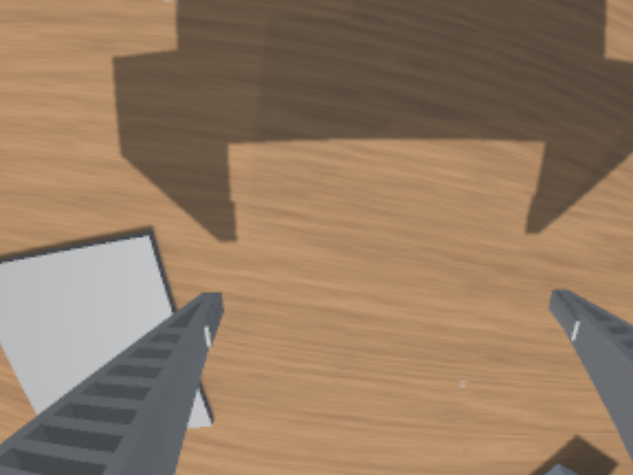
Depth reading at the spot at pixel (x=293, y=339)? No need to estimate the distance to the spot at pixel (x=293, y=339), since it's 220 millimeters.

220 millimeters

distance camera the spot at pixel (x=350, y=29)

172 millimeters

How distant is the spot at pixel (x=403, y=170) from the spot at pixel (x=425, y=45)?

51 millimeters

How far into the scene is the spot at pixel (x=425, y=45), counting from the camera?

174 millimeters

